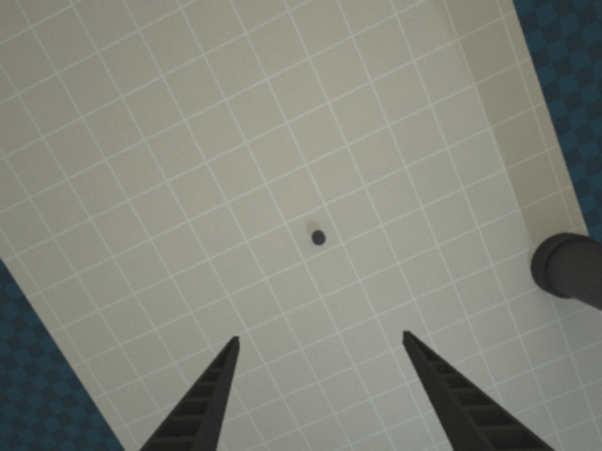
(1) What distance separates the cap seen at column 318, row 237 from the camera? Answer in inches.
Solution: 16.1 in
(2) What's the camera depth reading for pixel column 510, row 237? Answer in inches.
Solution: 16.8 in
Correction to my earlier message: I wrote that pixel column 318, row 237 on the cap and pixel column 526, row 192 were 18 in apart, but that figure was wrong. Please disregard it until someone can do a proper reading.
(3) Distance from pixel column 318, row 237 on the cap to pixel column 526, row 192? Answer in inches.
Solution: 11.3 in
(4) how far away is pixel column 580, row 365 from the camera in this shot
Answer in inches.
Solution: 18 in
